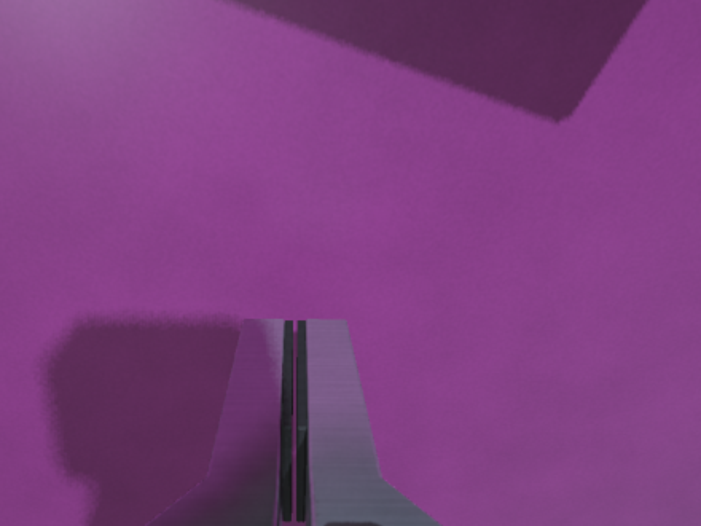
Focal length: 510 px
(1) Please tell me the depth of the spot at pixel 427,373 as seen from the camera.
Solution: about 0.113 m
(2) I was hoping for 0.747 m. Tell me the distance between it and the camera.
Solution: about 0.113 m
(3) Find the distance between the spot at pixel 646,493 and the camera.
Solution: about 0.148 m
